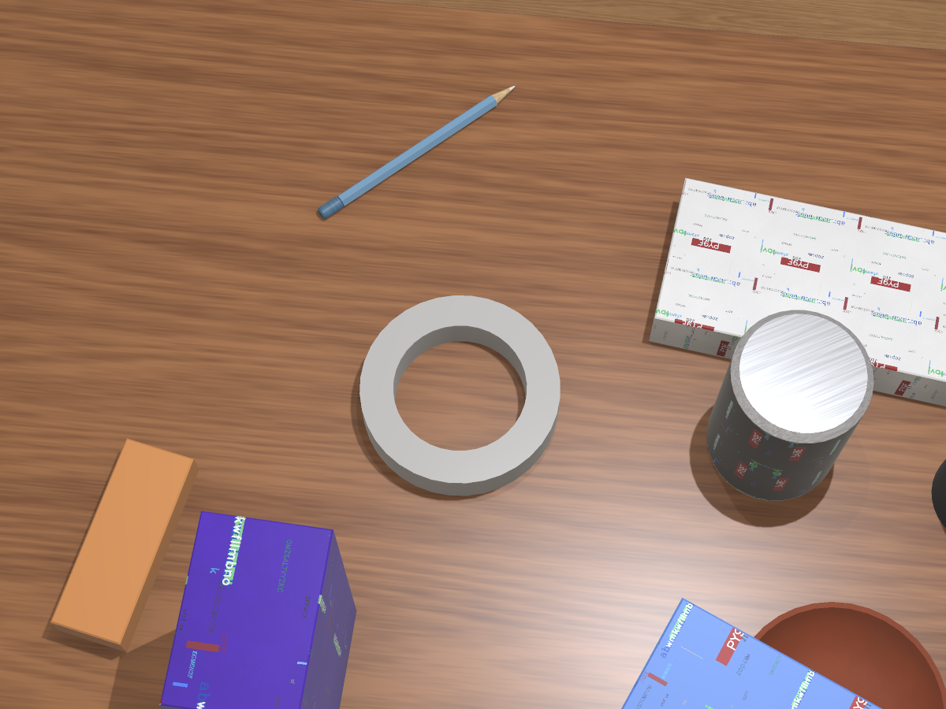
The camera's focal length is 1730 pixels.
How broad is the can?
~2.8 inches
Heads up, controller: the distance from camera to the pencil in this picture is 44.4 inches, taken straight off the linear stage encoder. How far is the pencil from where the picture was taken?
44.4 inches
